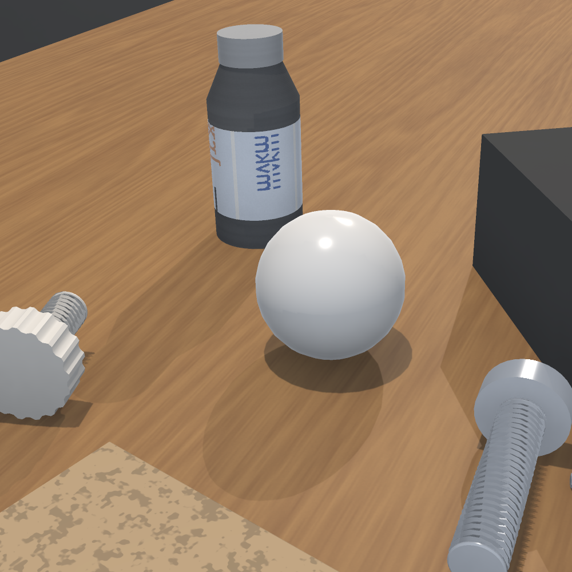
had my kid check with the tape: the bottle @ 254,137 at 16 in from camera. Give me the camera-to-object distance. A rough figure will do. 16 in
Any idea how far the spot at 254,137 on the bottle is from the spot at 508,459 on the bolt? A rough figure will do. 8 in
